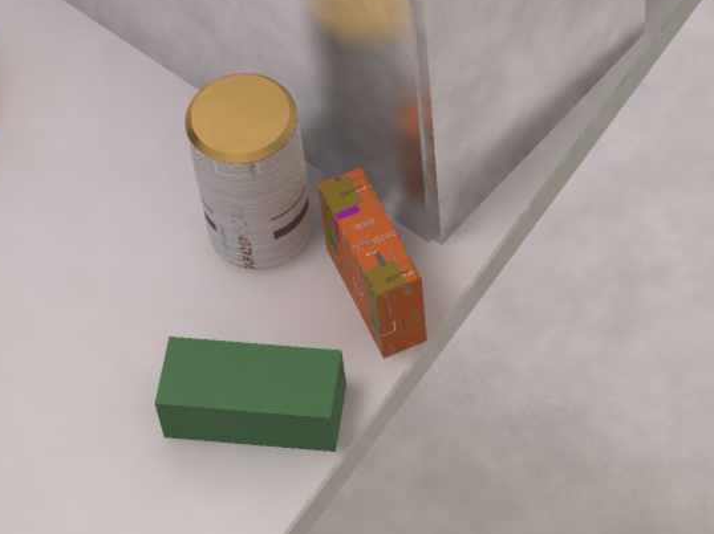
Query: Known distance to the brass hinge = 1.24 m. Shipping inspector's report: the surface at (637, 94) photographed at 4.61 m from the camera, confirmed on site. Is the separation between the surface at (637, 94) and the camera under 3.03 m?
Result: nope
